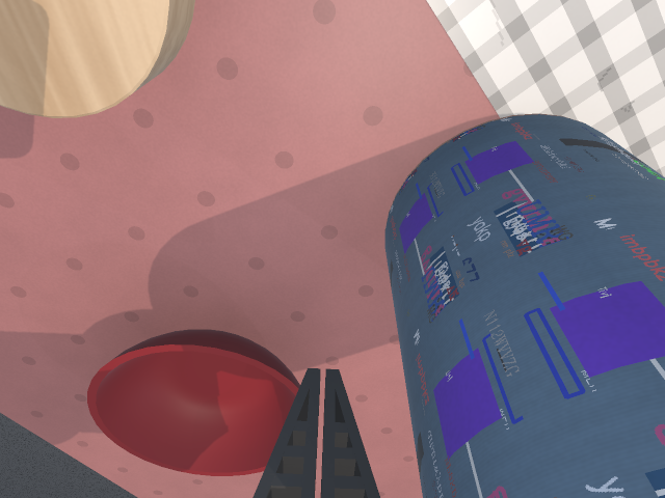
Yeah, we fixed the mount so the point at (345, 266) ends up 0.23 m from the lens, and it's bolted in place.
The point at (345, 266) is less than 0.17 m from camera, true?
Nope
